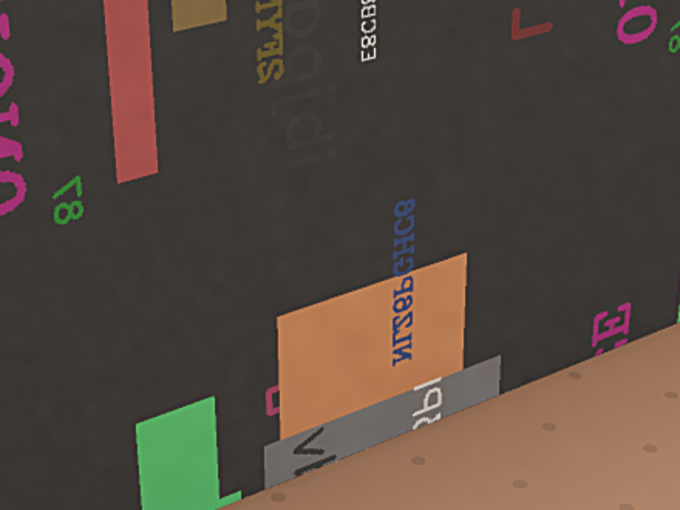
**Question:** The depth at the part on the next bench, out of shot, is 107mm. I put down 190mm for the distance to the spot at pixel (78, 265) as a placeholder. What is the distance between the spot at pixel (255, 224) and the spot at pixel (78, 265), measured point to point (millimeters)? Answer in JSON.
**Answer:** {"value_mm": 32}

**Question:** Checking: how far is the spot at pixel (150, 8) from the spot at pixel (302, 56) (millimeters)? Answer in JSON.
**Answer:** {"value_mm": 29}

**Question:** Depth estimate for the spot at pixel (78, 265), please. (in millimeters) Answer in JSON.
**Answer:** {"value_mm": 246}

